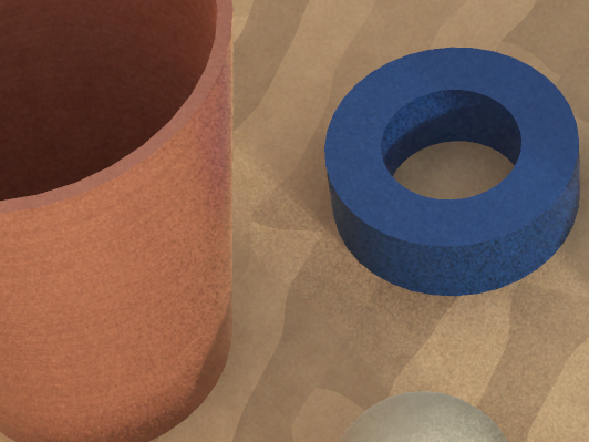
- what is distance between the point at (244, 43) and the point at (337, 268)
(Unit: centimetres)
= 7
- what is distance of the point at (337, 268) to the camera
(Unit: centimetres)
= 56
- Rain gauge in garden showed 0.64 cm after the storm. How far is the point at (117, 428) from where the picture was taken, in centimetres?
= 53
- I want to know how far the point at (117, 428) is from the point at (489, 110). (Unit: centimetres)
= 12
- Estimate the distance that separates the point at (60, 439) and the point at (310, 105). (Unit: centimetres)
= 11
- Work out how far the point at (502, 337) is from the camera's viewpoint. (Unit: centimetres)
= 55
